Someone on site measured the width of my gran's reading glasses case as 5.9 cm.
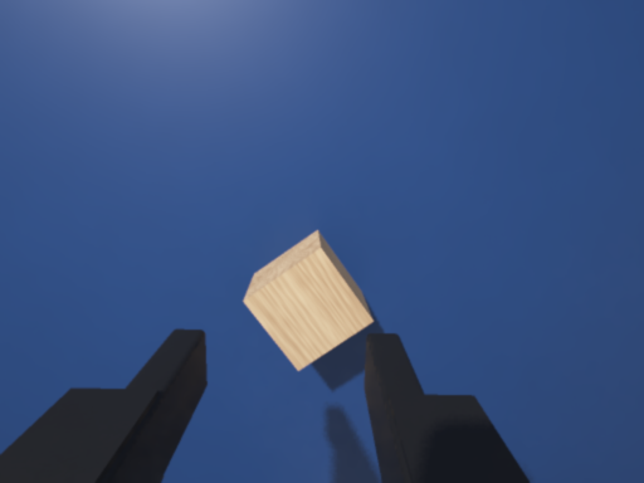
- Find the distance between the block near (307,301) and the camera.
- About 22.9 cm.
